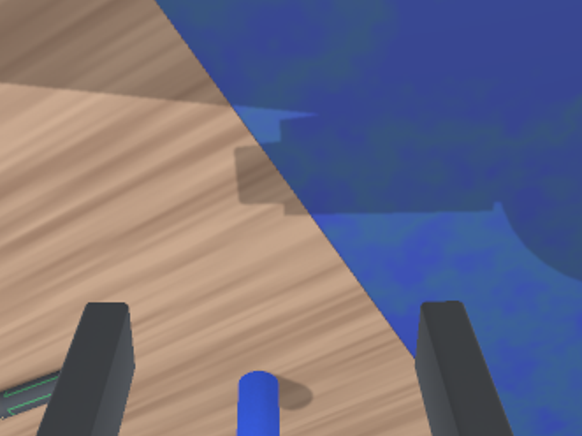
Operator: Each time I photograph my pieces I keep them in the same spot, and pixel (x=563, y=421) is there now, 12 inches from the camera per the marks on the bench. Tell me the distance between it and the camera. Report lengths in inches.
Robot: I'll go with the given 12 inches.
